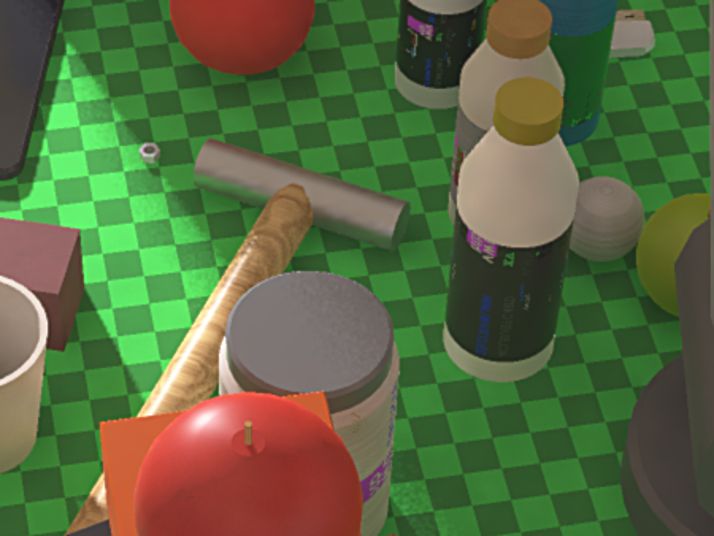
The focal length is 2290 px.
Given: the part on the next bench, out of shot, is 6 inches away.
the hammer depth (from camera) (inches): 44.5
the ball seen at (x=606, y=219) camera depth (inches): 44.7
